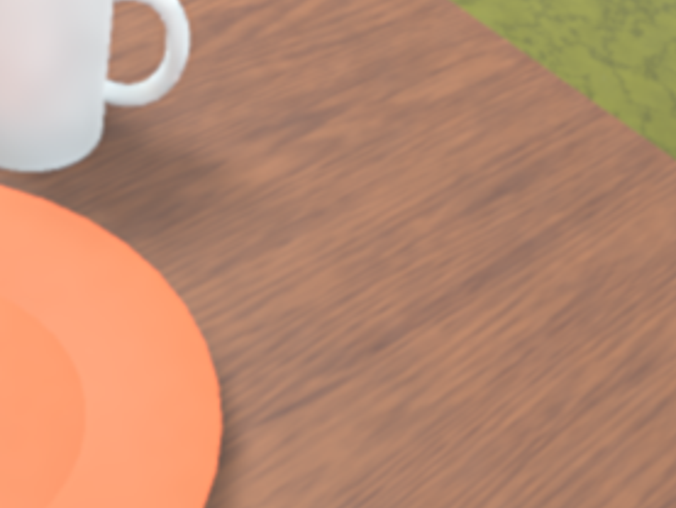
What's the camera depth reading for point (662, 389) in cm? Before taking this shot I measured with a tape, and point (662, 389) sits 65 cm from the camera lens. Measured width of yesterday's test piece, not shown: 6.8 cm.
65 cm.
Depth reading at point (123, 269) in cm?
Roughly 59.3 cm.
